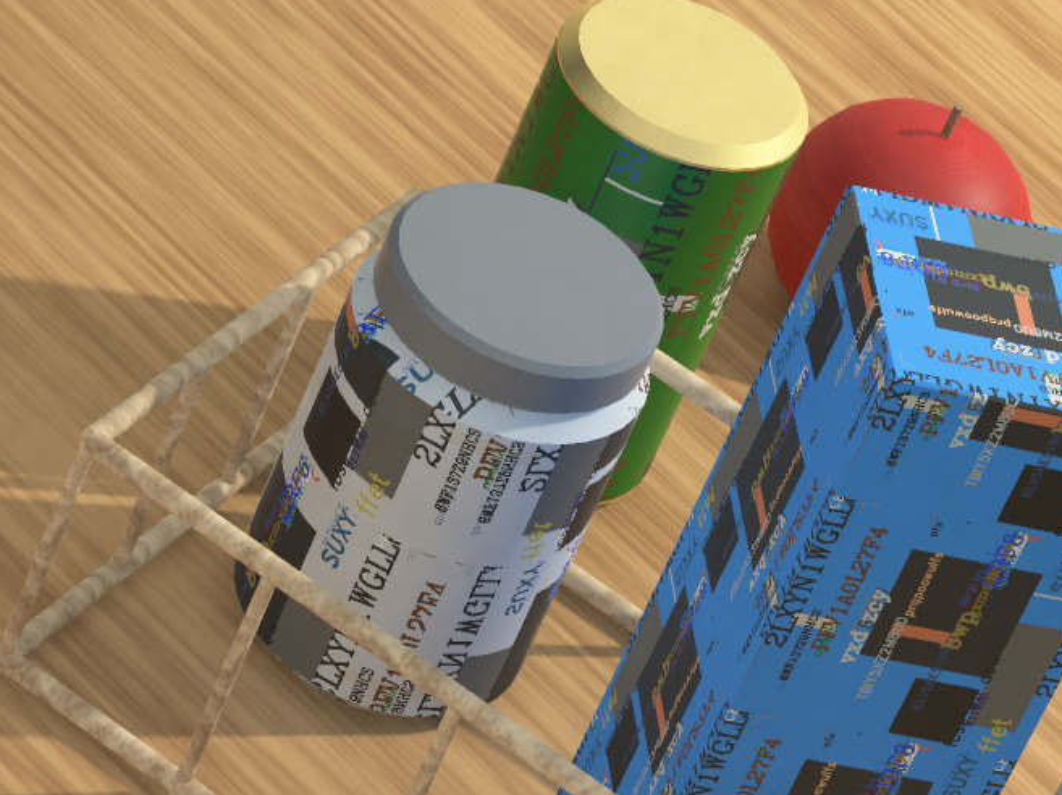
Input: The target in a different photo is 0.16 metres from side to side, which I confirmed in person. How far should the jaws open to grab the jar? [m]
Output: about 0.07 metres
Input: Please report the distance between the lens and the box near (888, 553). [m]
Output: about 1.46 metres
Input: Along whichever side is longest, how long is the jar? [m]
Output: about 0.11 metres
